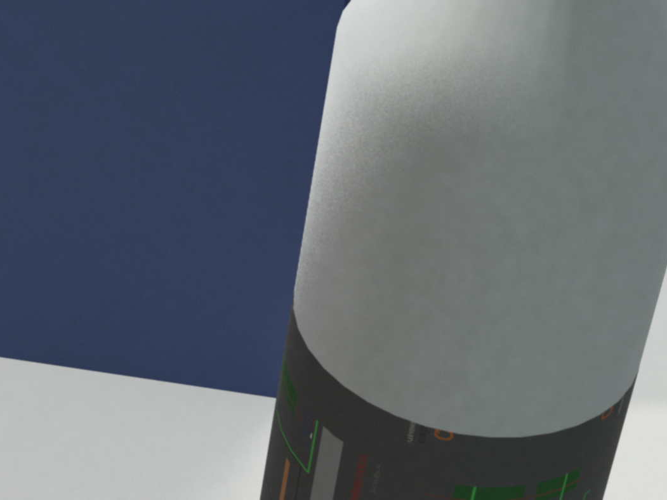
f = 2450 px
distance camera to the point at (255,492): 30.7 inches.
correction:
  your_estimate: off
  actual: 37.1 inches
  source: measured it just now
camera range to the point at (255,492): 37.1 inches.
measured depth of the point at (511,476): 27.9 inches.
